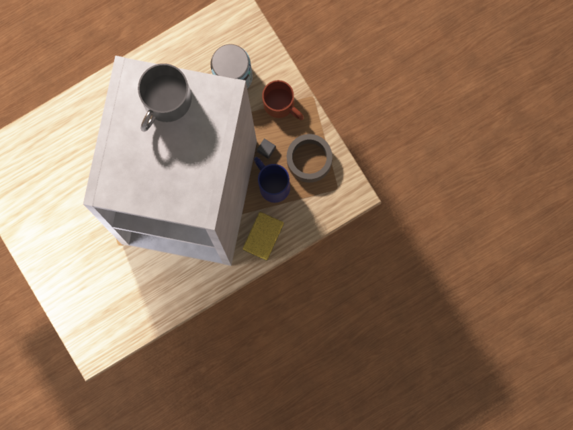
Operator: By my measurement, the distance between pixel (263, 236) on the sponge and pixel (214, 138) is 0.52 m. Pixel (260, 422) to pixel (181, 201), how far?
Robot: 1.15 m
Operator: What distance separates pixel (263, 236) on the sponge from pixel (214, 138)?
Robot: 0.52 m
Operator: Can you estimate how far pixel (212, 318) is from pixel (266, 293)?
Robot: 0.13 m
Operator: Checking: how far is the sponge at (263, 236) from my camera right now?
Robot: 3.06 m
